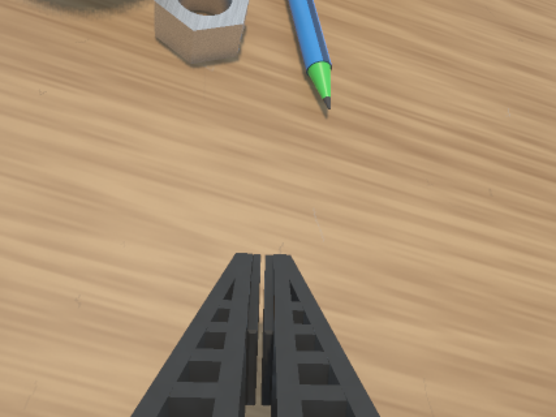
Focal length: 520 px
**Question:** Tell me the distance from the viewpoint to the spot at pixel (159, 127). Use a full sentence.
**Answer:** The distance between the lens and the spot at pixel (159, 127) is 18 centimetres.

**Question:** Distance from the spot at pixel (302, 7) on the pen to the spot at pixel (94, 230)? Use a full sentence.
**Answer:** Measured point to point, the spot at pixel (302, 7) on the pen and the spot at pixel (94, 230) are 12 centimetres apart.

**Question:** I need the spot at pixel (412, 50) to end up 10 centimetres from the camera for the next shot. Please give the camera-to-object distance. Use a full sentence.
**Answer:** The camera is separated from the spot at pixel (412, 50) by 23 centimetres.

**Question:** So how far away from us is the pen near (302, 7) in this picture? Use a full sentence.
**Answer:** Along the camera's viewing axis, the pen near (302, 7) is 21 centimetres out.

